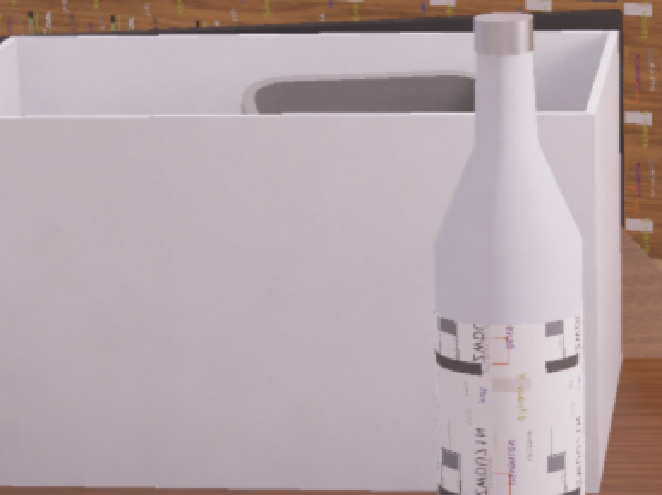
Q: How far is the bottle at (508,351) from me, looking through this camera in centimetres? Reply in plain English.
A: The depth is 170cm.
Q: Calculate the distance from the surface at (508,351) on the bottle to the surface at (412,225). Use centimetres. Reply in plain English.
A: Straight line: 22cm.
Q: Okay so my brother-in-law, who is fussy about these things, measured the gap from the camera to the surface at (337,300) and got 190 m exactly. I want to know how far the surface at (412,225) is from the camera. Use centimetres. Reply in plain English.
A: 190cm, roughly.
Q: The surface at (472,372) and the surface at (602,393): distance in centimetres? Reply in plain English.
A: That's roughly 28cm.
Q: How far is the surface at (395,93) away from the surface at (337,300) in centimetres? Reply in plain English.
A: roughly 21cm
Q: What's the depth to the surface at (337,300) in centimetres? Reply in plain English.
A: 190 m can't be right. It looks like about 192cm.
